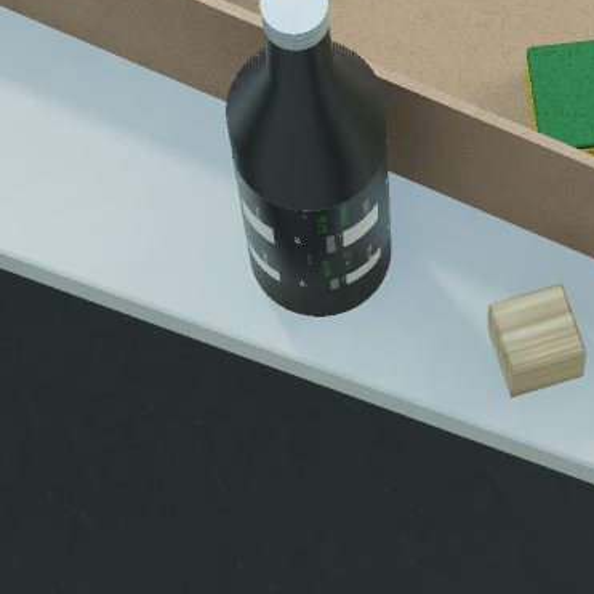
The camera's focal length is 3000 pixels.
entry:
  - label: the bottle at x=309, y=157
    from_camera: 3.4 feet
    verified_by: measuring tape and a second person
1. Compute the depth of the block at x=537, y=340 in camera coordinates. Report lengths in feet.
3.7 feet
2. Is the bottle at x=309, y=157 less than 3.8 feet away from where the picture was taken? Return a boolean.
True
